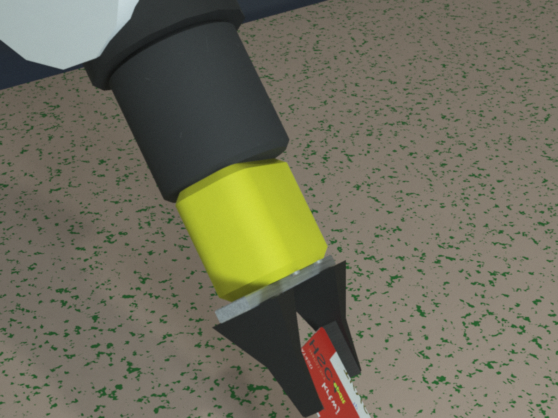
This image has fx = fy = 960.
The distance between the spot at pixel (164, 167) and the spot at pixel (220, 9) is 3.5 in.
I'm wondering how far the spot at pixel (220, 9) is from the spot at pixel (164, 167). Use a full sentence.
Taking depth into account, the spot at pixel (164, 167) and the spot at pixel (220, 9) are 3.5 in apart.

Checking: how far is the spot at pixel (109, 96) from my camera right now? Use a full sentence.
Measured from the camera, the spot at pixel (109, 96) is 44.1 in away.

